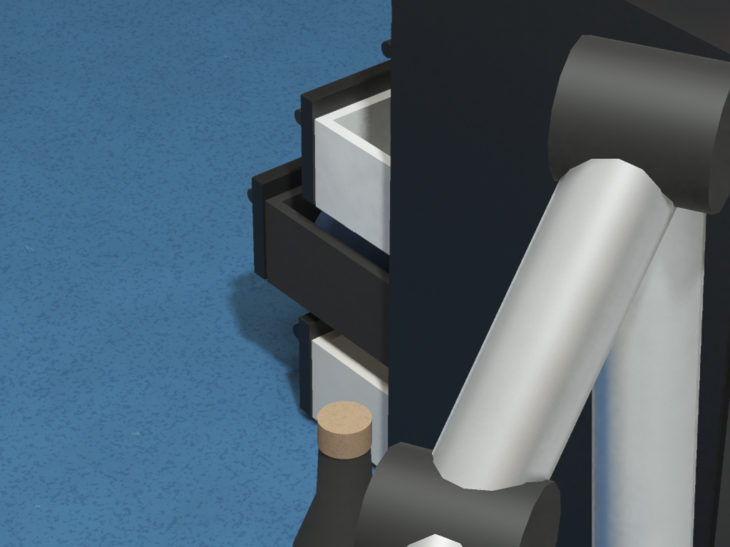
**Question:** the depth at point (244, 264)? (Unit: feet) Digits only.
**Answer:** 6.1

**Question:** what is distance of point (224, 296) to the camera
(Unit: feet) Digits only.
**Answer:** 6

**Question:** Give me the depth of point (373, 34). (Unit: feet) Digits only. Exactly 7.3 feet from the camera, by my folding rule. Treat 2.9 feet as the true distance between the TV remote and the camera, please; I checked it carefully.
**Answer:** 7.3

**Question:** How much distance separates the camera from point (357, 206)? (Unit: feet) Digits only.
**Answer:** 5.2

